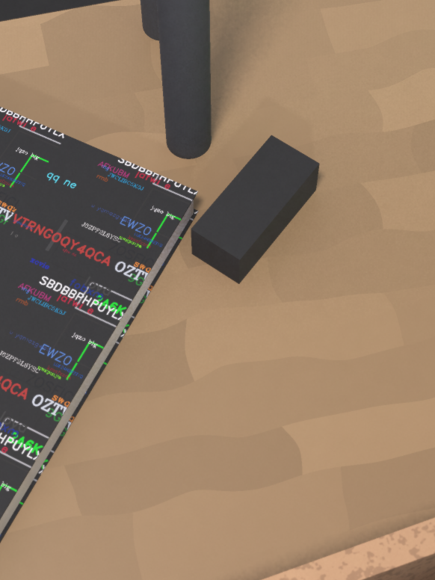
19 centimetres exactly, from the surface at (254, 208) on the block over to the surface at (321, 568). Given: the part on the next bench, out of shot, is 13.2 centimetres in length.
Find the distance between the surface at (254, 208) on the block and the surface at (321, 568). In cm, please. Based on your figure, 19 centimetres.
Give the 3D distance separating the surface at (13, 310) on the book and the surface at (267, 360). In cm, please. Straight line: 11.6 centimetres.
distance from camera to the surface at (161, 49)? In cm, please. Depth: 53 centimetres.
